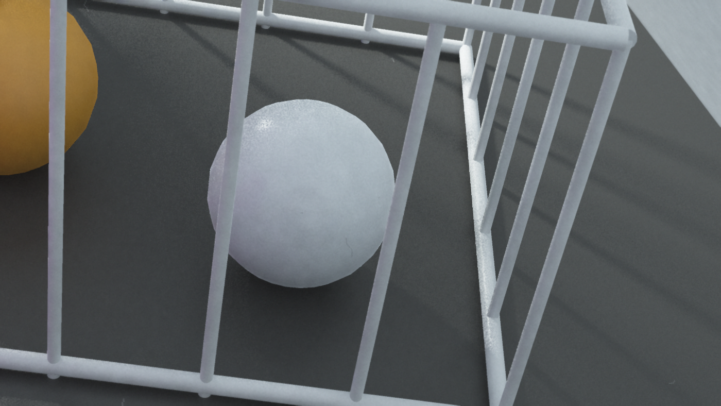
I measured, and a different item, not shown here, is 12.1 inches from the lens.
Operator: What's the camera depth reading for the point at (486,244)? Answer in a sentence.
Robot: It's roughly 18 inches from the lens.
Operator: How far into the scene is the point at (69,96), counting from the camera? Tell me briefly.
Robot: Roughly 17 inches from the viewpoint.
